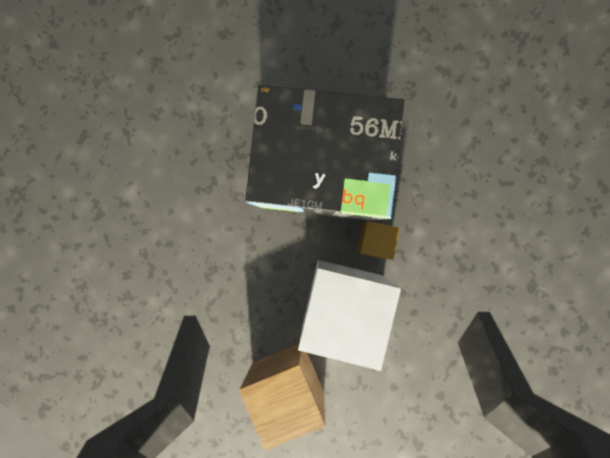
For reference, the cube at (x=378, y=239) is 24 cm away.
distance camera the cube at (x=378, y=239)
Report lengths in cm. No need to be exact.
24 cm

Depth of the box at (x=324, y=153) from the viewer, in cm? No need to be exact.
approximately 19 cm

